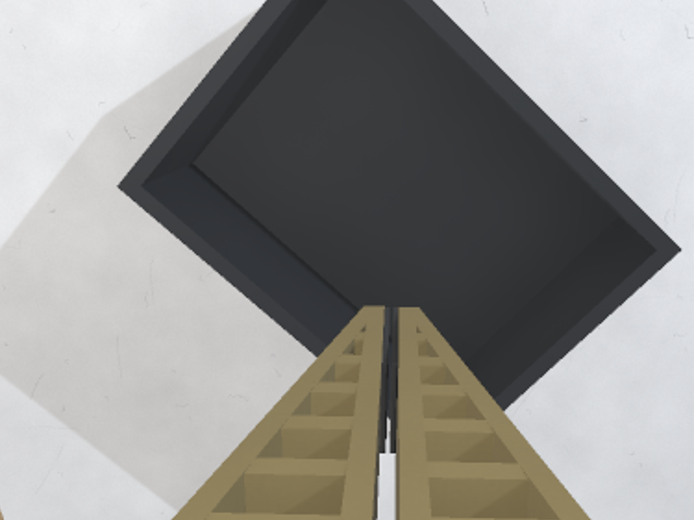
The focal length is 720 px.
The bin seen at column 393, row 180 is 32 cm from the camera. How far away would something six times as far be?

192 cm.

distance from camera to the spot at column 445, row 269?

32.8 cm.

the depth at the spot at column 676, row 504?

34.9 cm.

